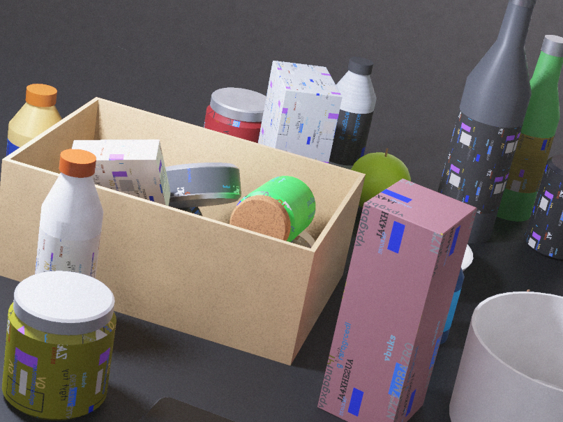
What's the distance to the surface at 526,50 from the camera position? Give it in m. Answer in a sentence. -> In camera coordinates, the surface at 526,50 has a depth of 2.185 metres.
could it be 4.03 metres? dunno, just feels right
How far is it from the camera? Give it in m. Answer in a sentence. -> The distance between the lens and the surface at 526,50 is 2.185 metres.
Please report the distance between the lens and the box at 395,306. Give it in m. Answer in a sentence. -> The distance between the lens and the box at 395,306 is 0.964 metres.
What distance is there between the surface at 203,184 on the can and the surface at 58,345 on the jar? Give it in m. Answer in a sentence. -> In the real scene, the surface at 203,184 on the can and the surface at 58,345 on the jar are separated by 0.276 metres, point to point.
